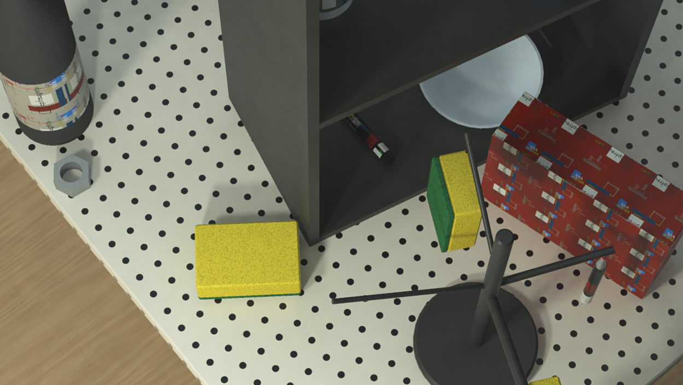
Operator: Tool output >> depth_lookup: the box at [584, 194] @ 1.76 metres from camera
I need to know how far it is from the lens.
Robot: The camera is 1.76 metres from the box at [584, 194].
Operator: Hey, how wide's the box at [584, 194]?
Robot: 0.22 metres wide.
